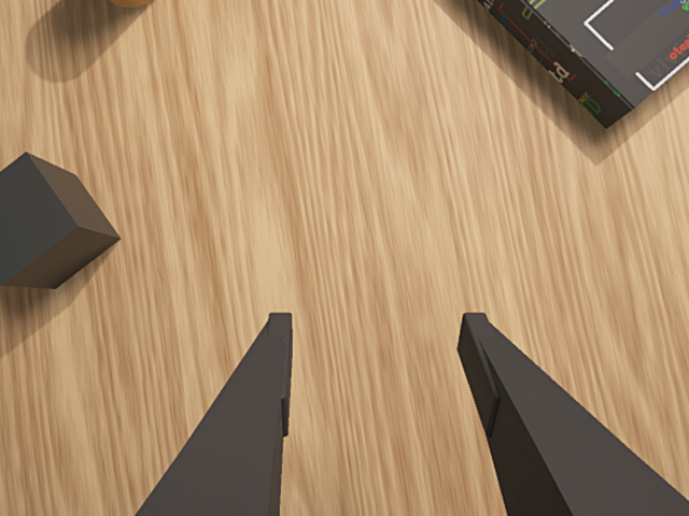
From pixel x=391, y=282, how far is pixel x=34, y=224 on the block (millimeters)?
about 150 mm
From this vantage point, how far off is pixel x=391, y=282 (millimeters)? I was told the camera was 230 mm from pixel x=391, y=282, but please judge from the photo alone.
about 244 mm
